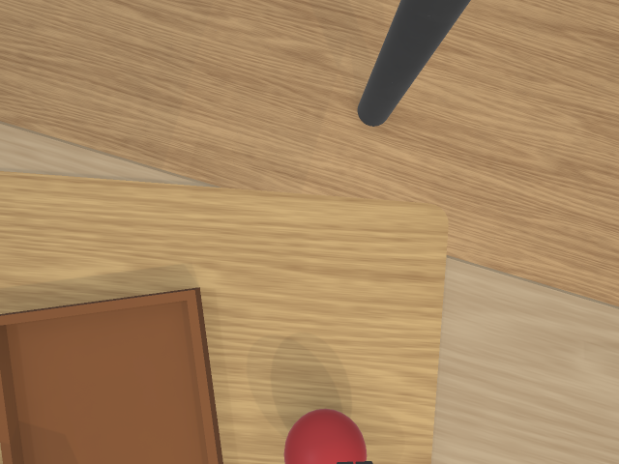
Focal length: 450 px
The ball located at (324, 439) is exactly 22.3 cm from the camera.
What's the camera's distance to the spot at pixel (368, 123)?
Approximately 95.1 cm
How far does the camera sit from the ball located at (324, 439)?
22.3 cm
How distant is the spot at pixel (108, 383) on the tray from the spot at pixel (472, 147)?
Approximately 89.1 cm
